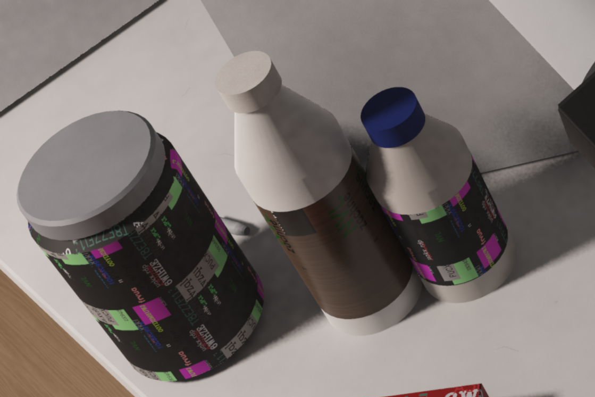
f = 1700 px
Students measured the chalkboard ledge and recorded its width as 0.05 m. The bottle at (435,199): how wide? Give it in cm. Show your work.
Distance from the camera ≈ 87.6 cm
Edges: (386, 216), (478, 170)
Size in pixels = √((478 − 386)² + (216 − 170)²) = 103 px
Real size = distance from the camera × size in pixels / focal length = 87.6 × 103 / 1700 = 5.3 cm
